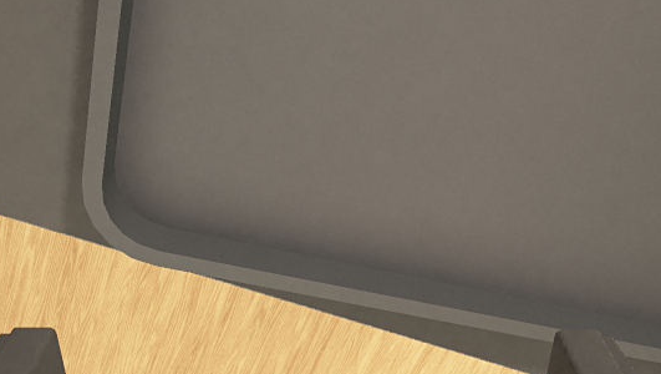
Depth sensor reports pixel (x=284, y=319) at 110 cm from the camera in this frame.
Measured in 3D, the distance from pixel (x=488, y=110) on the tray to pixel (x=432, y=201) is 3.1 cm.
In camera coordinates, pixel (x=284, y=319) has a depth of 110 cm.
